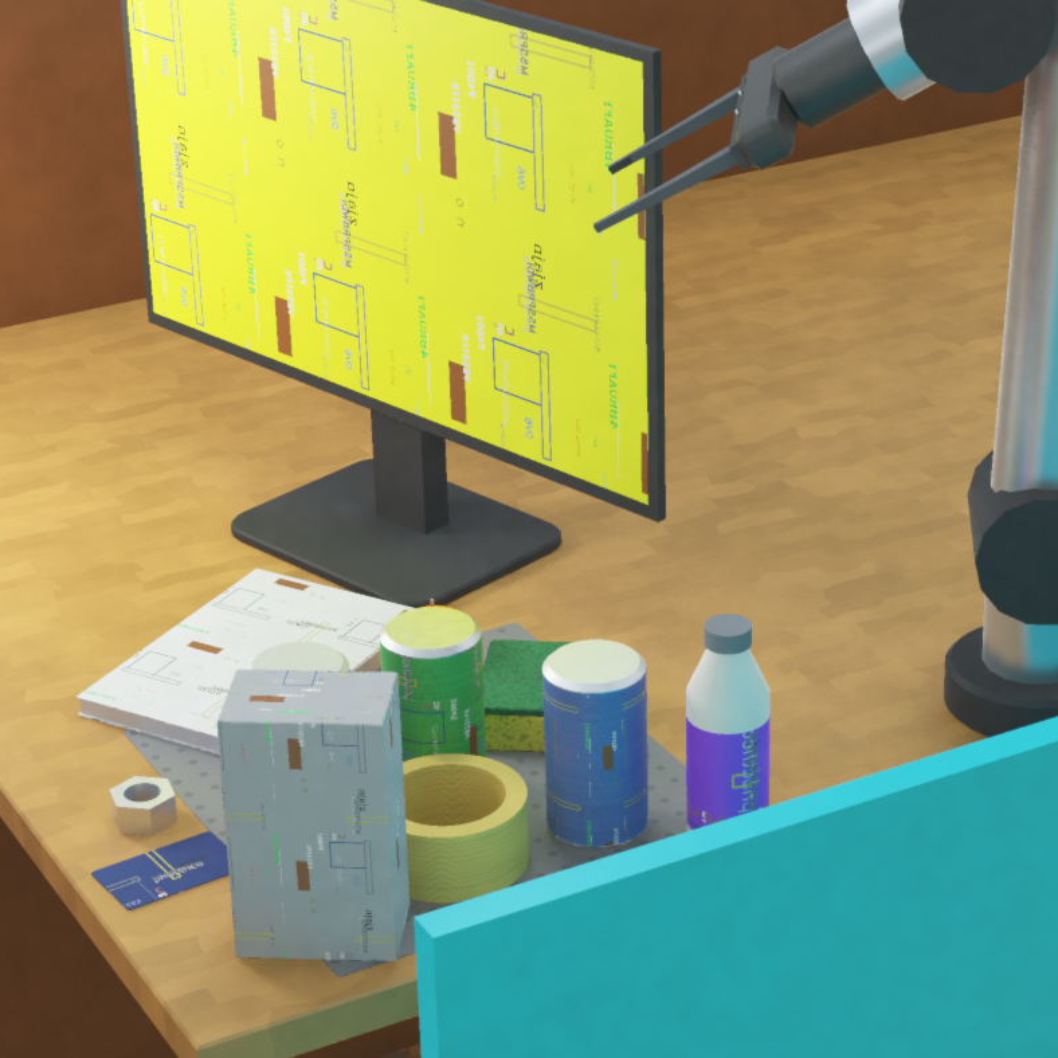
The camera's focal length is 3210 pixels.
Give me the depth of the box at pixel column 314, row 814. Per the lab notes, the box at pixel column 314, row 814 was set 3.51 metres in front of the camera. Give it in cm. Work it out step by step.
Depth ≈ 351.0 cm (as stated)
There's nothing to calculate: the depth is 351.0 cm.
